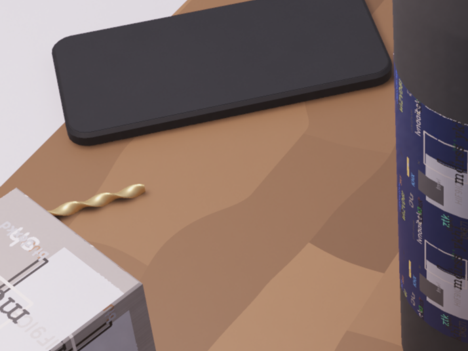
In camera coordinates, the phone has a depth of 73.4 centimetres.
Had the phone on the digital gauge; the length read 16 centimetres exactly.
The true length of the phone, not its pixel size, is 16 centimetres.
